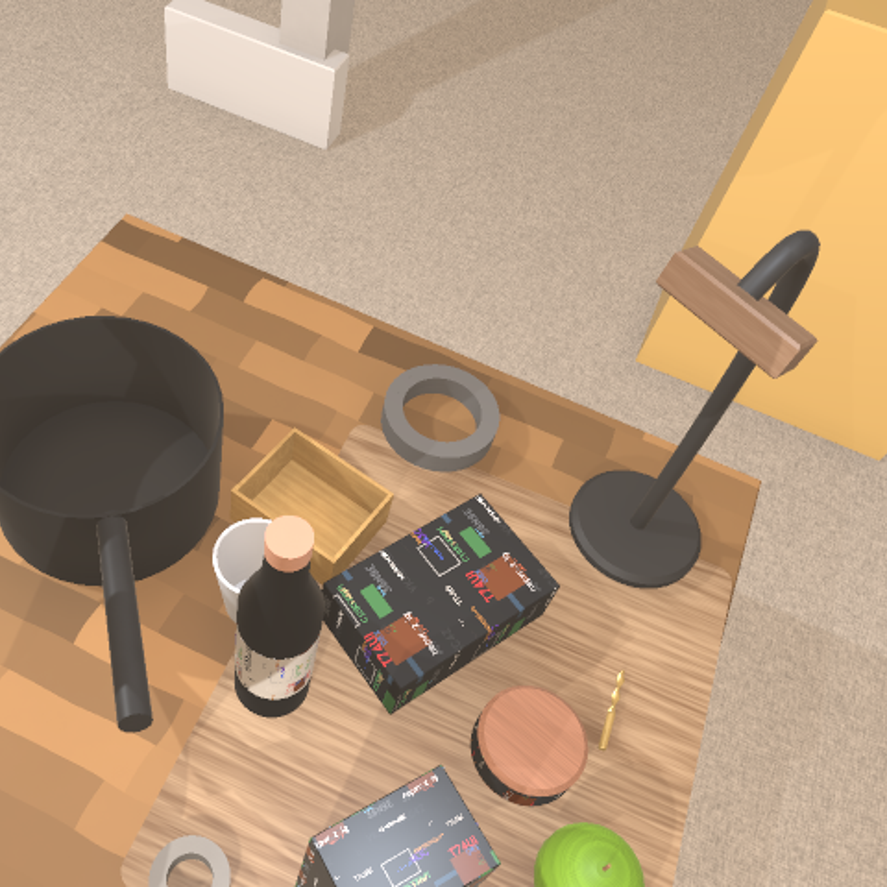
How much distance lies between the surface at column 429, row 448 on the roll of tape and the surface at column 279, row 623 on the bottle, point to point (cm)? Straight line: 30.8 centimetres.
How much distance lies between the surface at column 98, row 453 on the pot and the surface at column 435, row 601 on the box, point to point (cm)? It's about 33.3 centimetres.
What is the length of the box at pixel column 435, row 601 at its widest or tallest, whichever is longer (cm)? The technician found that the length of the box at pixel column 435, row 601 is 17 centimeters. Based on your figure, 17 centimetres.
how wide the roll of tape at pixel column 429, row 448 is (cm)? 11 centimetres
